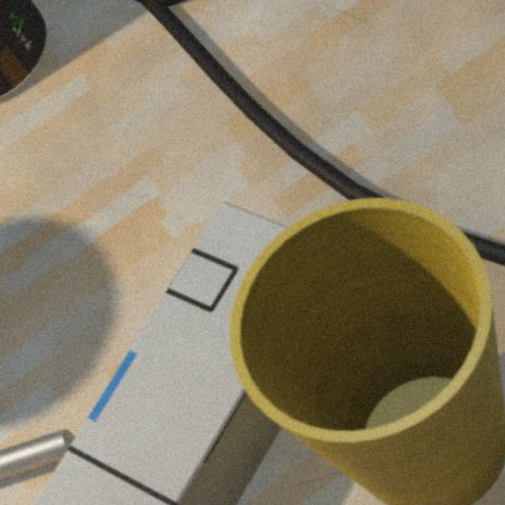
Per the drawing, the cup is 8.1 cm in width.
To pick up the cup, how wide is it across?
8.1 cm
